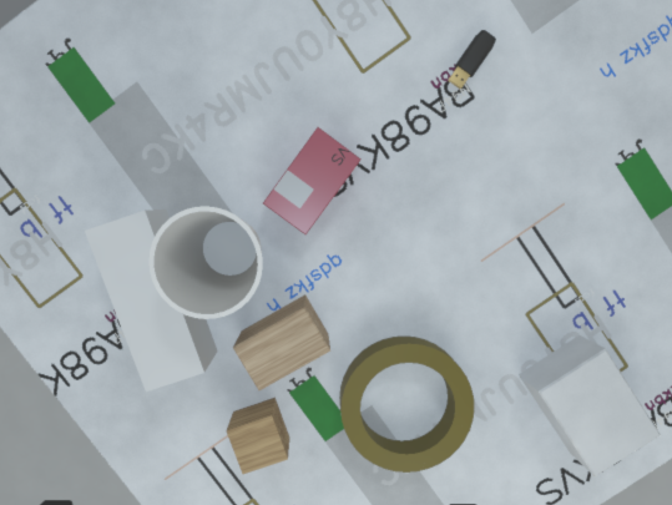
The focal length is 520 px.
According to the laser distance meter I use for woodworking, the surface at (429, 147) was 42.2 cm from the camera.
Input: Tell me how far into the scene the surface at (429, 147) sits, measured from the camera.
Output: 42.2 cm
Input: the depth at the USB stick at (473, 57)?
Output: around 40.6 cm
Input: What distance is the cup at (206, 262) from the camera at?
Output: around 41.7 cm
